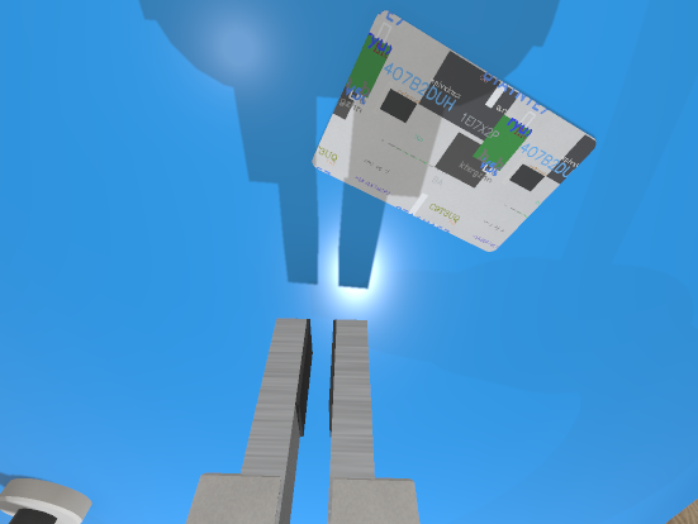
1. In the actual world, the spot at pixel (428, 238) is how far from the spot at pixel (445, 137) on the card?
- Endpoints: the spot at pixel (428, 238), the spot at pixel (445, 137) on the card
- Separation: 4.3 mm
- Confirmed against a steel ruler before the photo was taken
It looks closer to 4.3 cm, so I'd double-check that 4.3 mm.
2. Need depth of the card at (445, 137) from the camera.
Approx. 11.8 cm.
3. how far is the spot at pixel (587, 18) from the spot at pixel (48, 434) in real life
Approx. 44.2 cm.
